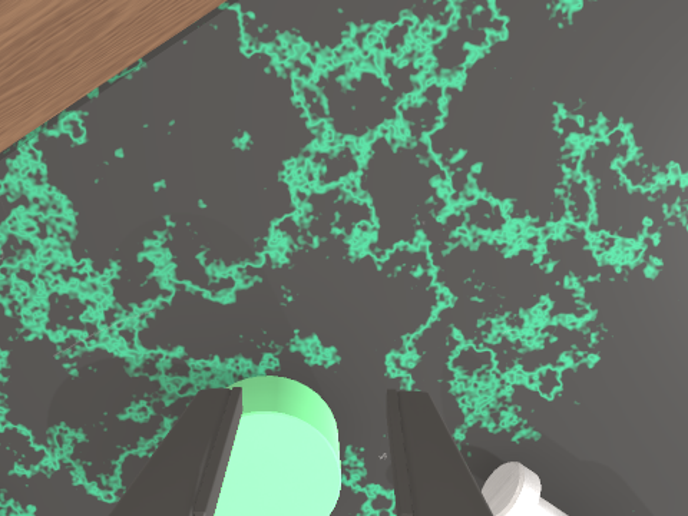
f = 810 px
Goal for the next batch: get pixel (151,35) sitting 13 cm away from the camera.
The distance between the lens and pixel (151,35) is 86 cm.
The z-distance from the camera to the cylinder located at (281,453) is 25 cm.
